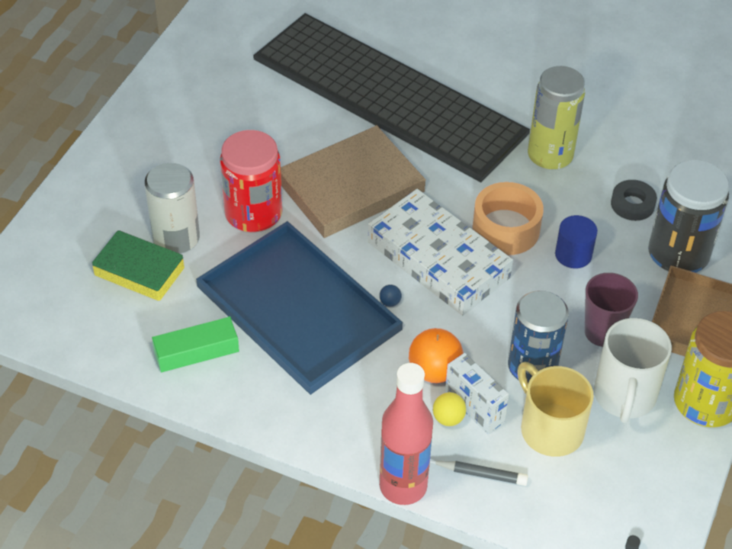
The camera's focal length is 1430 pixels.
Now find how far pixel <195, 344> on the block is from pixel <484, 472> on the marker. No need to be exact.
About 0.4 m.
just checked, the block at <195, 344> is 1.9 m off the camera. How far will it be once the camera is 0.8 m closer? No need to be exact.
1.1 m.
